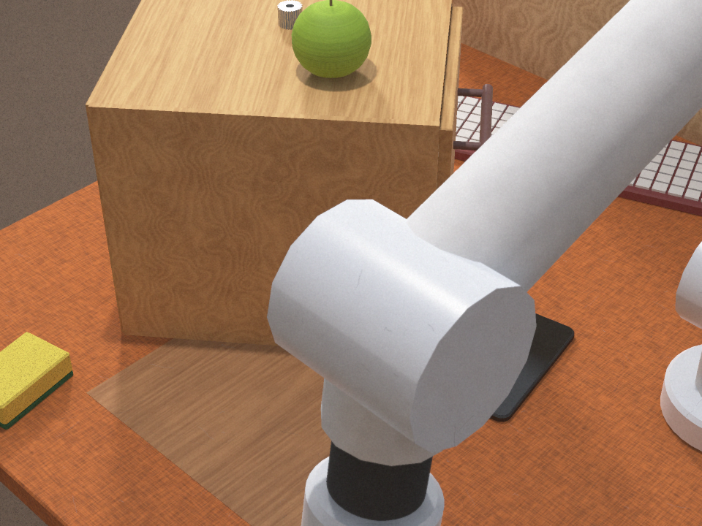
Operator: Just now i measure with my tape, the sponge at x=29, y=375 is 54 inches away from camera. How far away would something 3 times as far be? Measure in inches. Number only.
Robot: 162
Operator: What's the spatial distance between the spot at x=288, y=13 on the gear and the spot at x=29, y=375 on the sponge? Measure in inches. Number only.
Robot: 19.7
